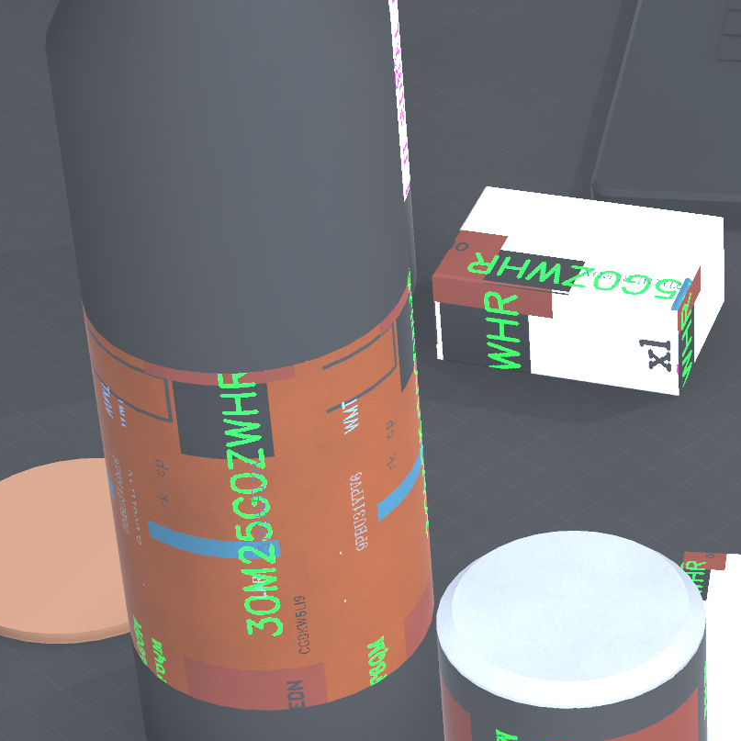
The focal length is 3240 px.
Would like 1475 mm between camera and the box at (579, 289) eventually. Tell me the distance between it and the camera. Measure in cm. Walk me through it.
Physical size ~ 9.8 cm
Opposite edges: (436, 268), (719, 309)
Size in the image = sqrt((719 - 436)**2 + (309 - 268)**2) = 286 px
Distance = focal length * physical size / size in the image = 3240 * 9.8 / 286 = 111.0 cm
